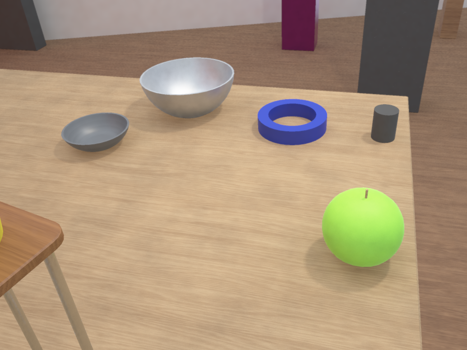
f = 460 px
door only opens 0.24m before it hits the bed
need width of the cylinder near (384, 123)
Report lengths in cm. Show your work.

Depth ~ 67.4 cm
Opposite edges: (372, 121), (396, 125)
Apparent span = sqrt((396 - 372)**2 + (125 - 121)**2) = 24 px
True span = depth * apparent span / focal length = 67.4 * 24 / 460 = 3.5 cm
